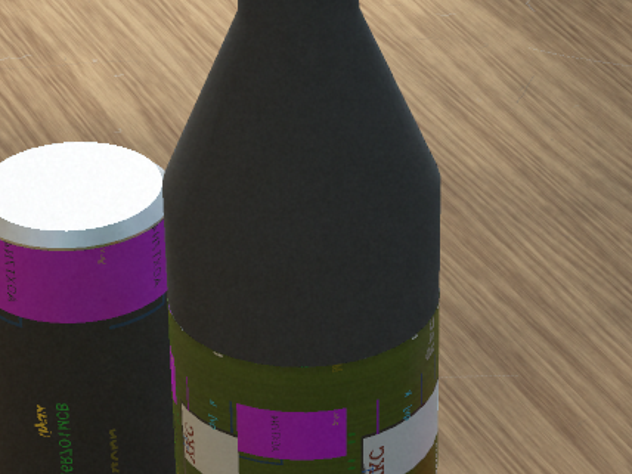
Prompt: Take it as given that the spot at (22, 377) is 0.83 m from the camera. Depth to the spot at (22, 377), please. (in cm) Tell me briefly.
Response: Seen from the camera, the spot at (22, 377) lies at a depth of 83 cm.

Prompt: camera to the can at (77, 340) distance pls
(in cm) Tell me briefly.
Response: Seen from the camera, the can at (77, 340) lies at a depth of 81.7 cm.

